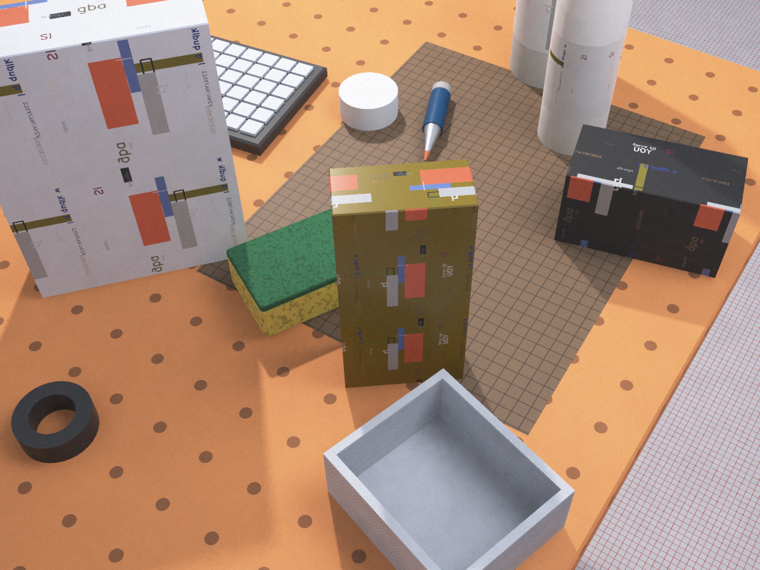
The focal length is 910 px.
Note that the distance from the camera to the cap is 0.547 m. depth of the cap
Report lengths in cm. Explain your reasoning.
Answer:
Depth ≈ 54.7 cm (your figure)
So the depth is 54.7 cm.
